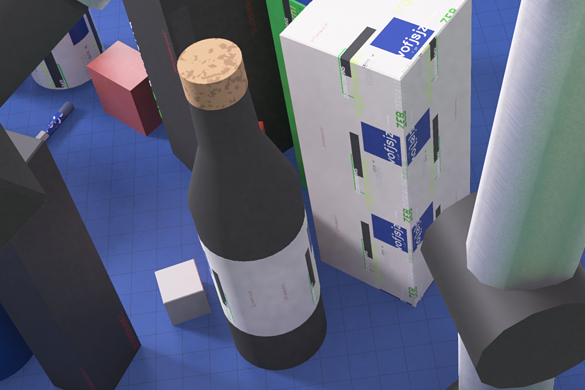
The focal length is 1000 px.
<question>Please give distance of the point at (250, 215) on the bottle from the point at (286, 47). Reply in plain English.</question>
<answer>Just about 0.089 meters.</answer>
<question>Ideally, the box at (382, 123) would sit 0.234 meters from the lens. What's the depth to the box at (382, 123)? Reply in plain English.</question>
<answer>It's about 0.513 meters away.</answer>
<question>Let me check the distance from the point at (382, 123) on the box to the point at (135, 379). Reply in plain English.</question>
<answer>The distance is about 0.237 meters.</answer>
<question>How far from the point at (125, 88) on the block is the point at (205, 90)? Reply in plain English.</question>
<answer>My estimate is 0.284 meters.</answer>
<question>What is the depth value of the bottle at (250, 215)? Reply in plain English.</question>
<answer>Depth: 0.505 meters.</answer>
